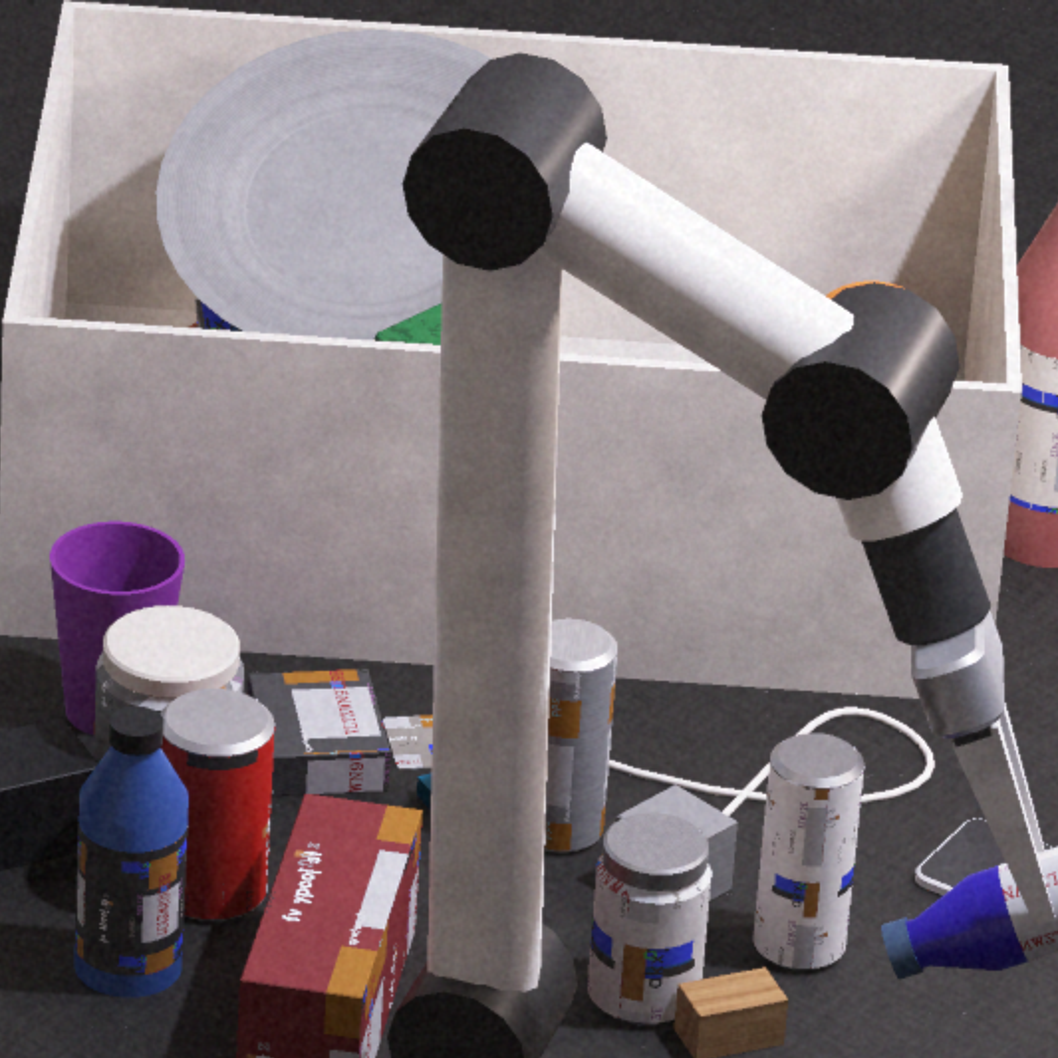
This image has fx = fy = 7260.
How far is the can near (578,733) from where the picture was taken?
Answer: 4.18m
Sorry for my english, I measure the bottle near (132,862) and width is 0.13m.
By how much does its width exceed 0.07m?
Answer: 0.06m
